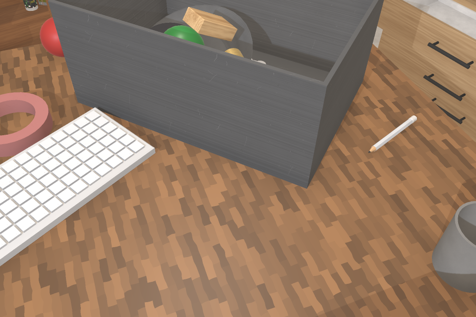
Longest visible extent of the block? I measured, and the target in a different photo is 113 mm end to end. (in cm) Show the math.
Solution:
Depth ≈ 67.9 cm
Edge pixels: (184, 17), (235, 32)
Span in the image = √((235 - 184)² + (32 - 17)²) = 53 px
Focal length ≈ 470 px
Actual span = depth · span in the image / focal length = 67.9 · 53 / 470 = 7.7 cm
